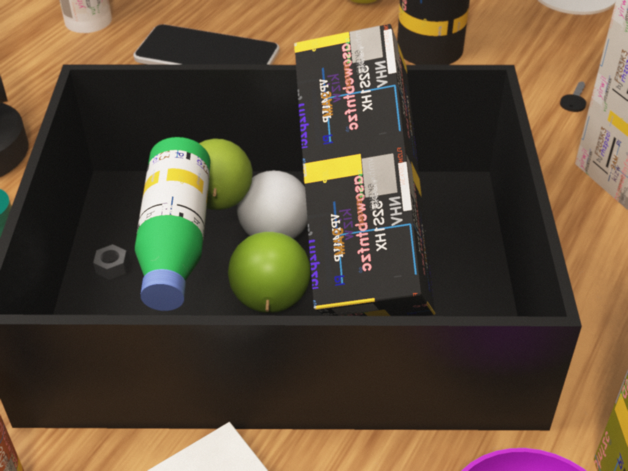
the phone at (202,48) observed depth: 1035 millimetres
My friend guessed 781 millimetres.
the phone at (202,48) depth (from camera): 1035 millimetres
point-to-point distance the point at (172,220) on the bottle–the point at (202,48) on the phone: 430 millimetres
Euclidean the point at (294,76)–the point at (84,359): 324 millimetres
